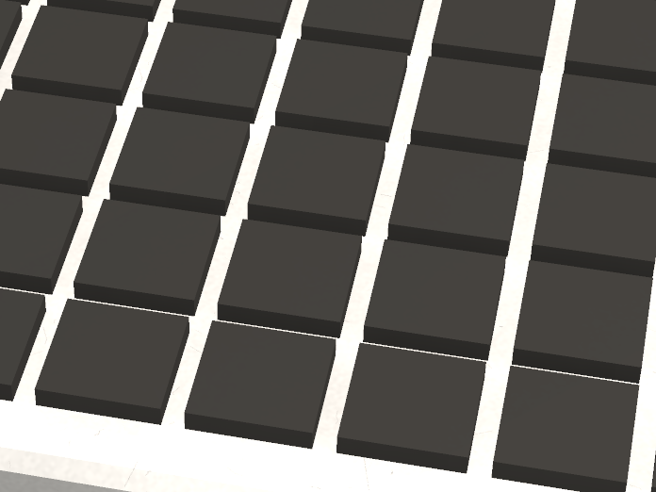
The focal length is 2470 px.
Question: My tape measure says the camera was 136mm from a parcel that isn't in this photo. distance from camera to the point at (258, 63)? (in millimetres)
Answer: About 350mm from the camera.

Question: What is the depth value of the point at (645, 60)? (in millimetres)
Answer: About 352mm from the camera.

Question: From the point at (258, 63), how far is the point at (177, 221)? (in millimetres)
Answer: Close to 34mm.

